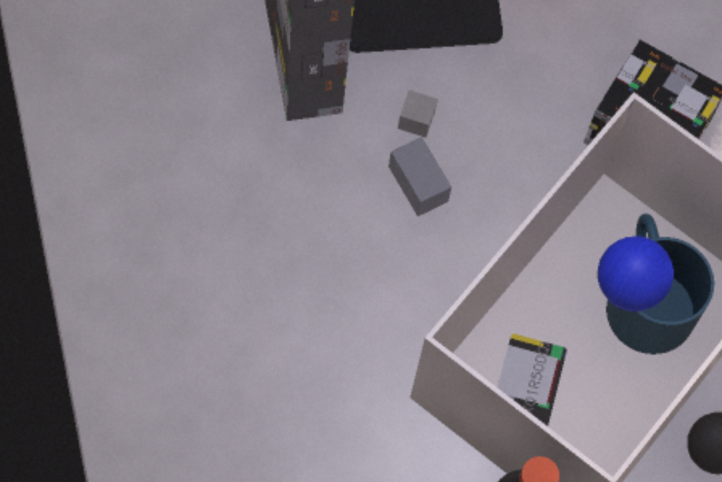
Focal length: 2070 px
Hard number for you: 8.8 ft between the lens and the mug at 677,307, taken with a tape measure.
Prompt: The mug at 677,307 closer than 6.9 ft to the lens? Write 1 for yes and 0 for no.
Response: 0

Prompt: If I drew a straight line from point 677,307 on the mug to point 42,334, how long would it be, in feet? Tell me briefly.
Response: 4.3 ft

